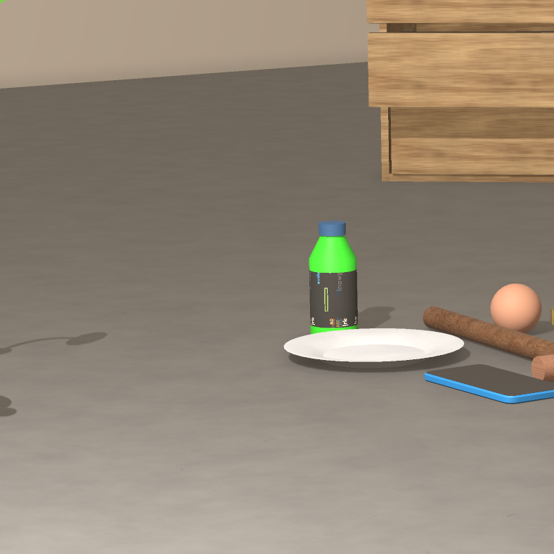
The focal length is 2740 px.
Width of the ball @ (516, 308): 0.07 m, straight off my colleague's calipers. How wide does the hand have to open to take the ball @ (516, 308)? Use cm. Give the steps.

True span: about 7.0 cm (given)
No estimate is needed, so the answer is 7.0 cm.
